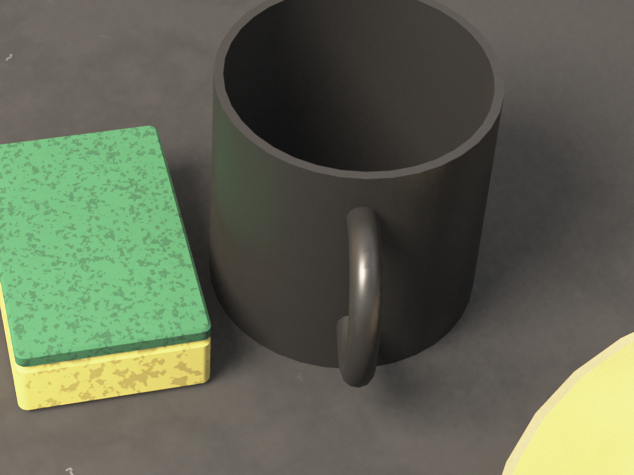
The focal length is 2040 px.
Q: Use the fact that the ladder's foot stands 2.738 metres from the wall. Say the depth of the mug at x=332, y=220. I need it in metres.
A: Looks like 0.619 metres.
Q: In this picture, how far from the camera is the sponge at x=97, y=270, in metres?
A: 0.655 metres or so.
